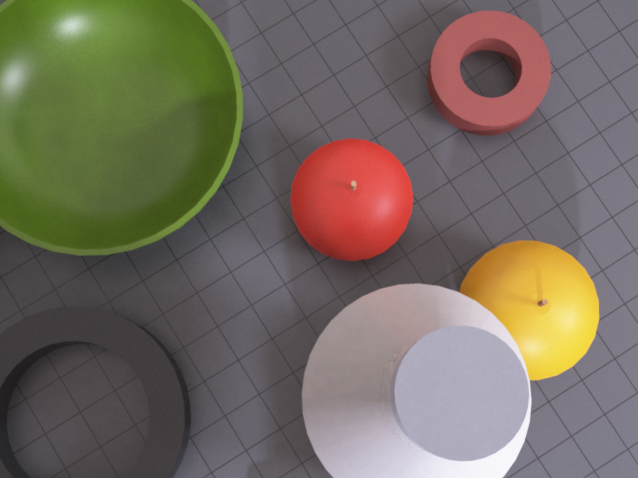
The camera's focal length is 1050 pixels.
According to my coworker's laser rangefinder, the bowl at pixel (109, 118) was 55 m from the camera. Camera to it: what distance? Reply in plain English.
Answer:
55 m can't be right. It looks like about 55 centimeters.
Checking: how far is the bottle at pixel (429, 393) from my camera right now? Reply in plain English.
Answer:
Its depth is about 23.3 centimeters.
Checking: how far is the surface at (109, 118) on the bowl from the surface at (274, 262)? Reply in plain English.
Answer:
About 11.6 centimeters.
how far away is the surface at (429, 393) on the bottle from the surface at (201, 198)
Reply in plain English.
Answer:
approx 29.9 centimeters
